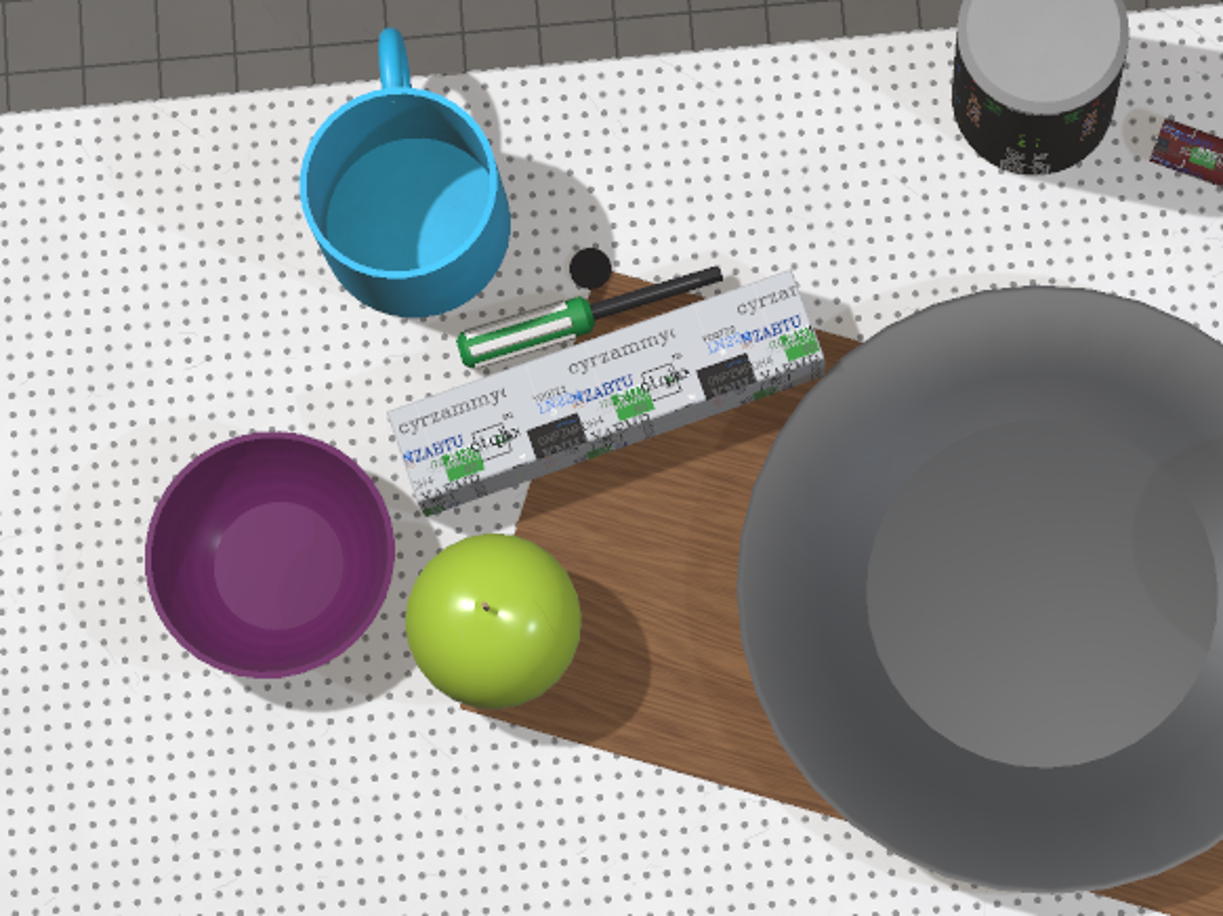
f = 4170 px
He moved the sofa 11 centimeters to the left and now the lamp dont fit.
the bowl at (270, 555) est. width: 11 centimeters.
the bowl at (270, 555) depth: 184 centimeters.
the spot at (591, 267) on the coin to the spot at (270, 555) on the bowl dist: 19 centimeters.
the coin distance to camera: 187 centimeters.
